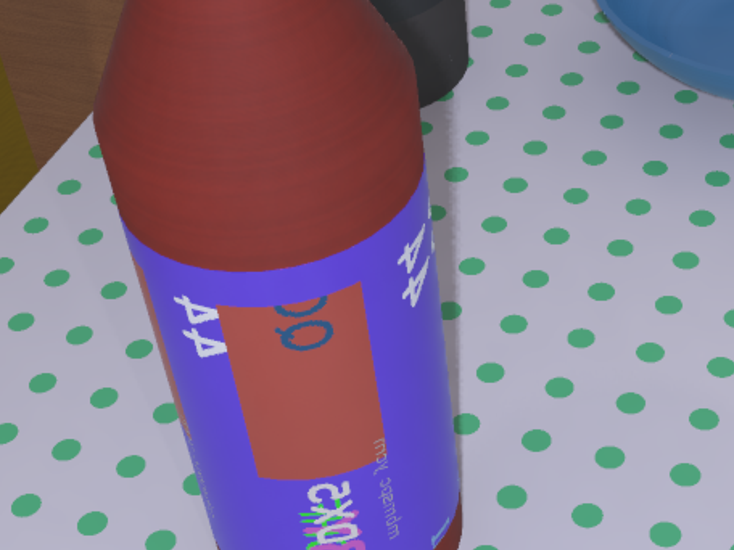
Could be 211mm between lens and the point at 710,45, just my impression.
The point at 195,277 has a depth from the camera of 313mm.
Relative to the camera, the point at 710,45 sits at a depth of 566mm.
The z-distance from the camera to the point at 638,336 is 460mm.
